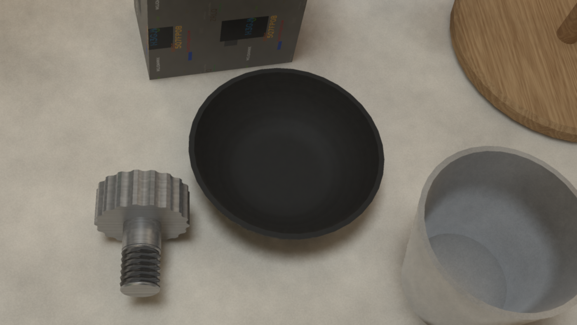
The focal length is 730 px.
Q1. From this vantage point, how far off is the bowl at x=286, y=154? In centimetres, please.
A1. 43.1 cm

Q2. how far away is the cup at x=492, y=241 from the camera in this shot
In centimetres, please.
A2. 41.4 cm

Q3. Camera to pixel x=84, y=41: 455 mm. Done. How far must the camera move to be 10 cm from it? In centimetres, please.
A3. 35.5 cm

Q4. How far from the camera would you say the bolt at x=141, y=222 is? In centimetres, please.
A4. 36.5 cm

